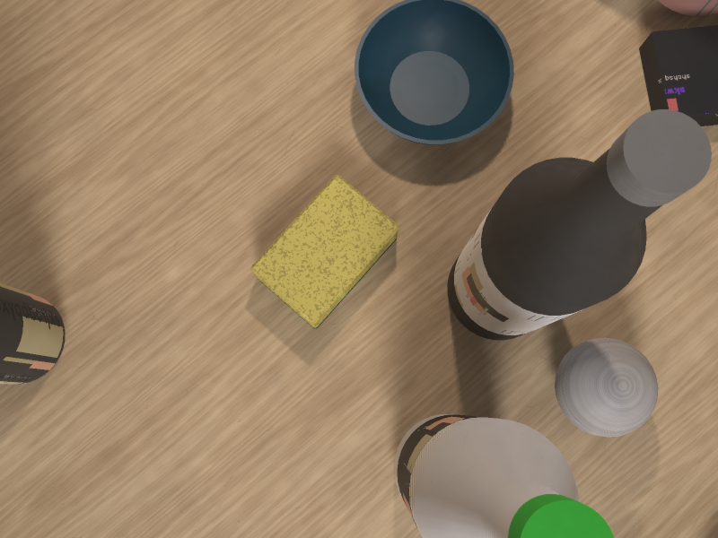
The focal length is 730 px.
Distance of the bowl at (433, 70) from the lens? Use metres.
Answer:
0.572 metres
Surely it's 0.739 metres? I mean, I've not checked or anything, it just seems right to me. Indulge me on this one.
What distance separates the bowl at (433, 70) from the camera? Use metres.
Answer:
0.572 metres
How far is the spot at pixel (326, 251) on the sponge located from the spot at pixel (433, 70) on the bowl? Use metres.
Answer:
0.175 metres
